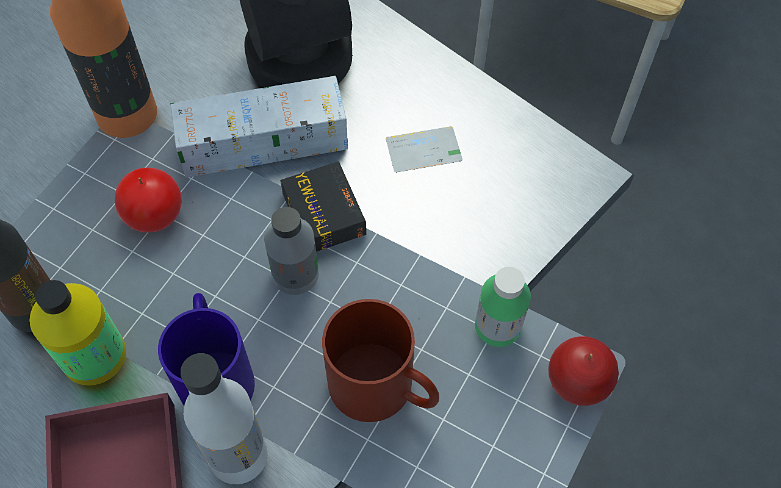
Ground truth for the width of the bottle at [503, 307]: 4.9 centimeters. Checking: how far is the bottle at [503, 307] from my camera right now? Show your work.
Physical size ≈ 4.9 cm (as stated)
Opposite edges: (479, 300), (526, 313)
Size in pixels = sqrt((526 - 479)^2 + (313 - 300)^2) = 49 px
Focal length ≈ 930 px
Distance = focal length * physical size / size in pixels = 930 * 4.9 / 49 = 93.0 cm
